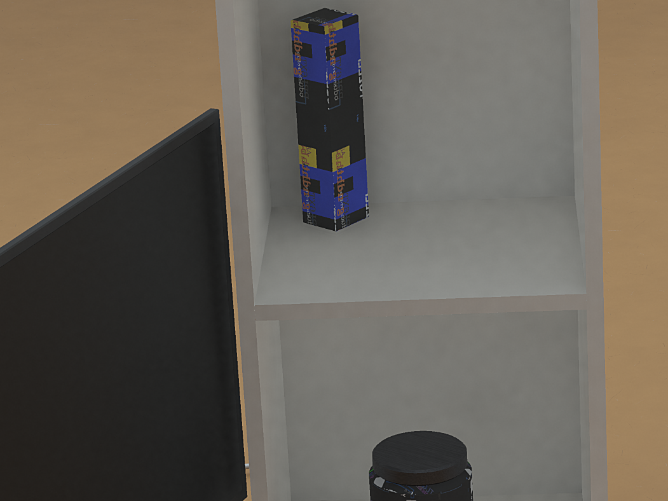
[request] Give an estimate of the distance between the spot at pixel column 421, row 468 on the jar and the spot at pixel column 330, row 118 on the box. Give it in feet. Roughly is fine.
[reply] roughly 1 foot
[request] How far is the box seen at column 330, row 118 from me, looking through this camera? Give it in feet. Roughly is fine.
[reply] roughly 8 feet
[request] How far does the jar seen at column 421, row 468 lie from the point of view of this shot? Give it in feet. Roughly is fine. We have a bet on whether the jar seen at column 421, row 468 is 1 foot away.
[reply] roughly 8 feet
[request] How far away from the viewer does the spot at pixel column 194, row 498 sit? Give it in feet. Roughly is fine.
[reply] roughly 7 feet
